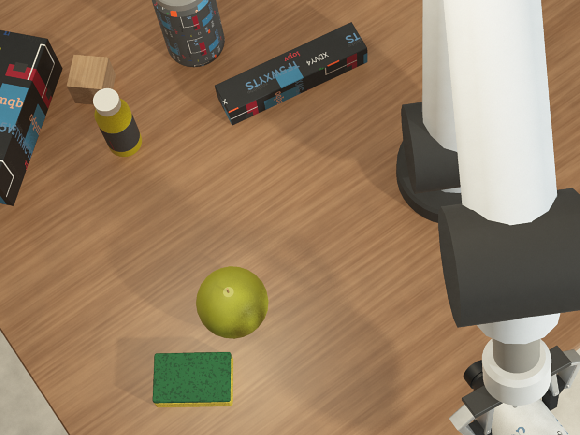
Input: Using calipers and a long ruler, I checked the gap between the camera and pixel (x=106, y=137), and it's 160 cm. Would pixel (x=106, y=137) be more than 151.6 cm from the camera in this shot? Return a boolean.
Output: true
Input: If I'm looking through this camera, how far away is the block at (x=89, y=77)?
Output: 164.1 cm
